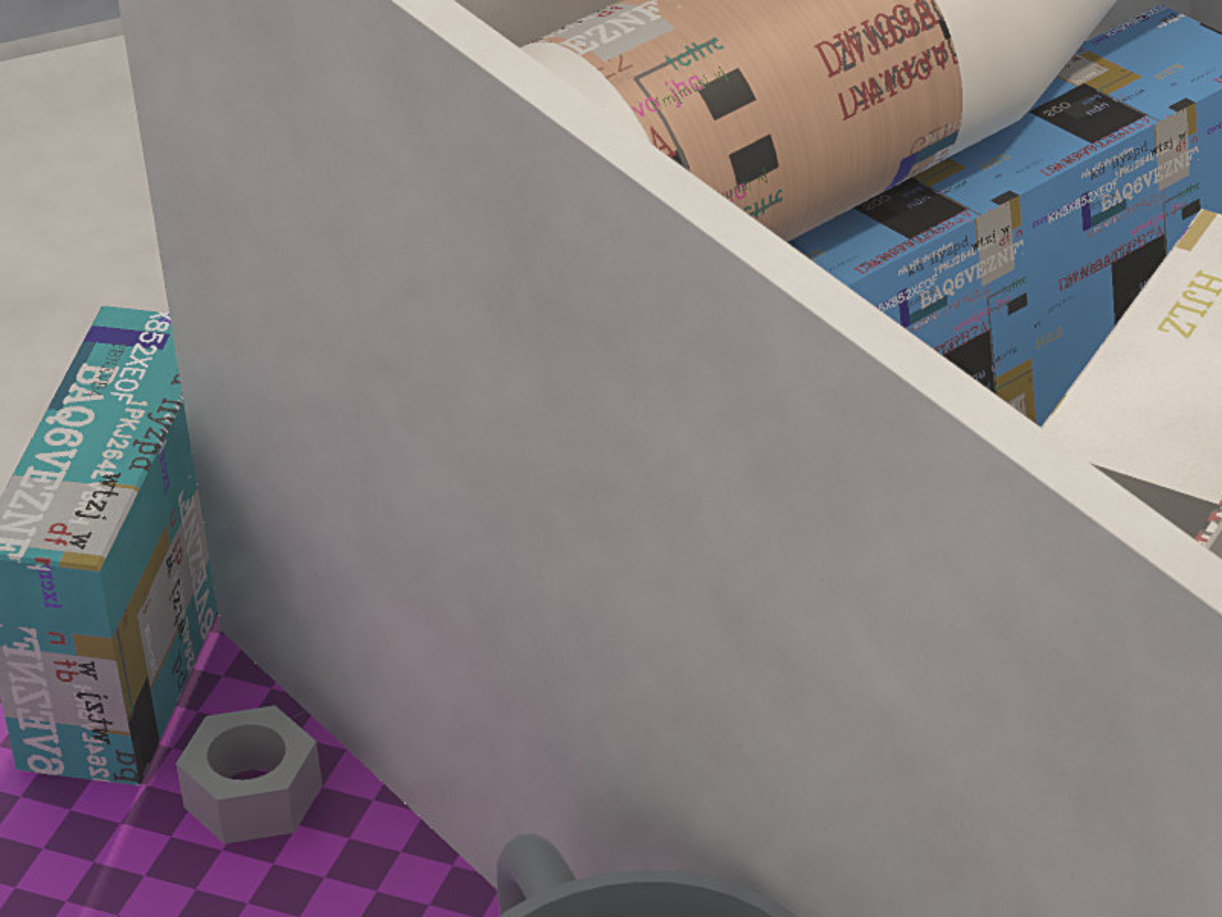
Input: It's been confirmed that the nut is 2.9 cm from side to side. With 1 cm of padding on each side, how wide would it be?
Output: 4.9 cm
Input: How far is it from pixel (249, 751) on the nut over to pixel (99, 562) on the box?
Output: 6.2 cm
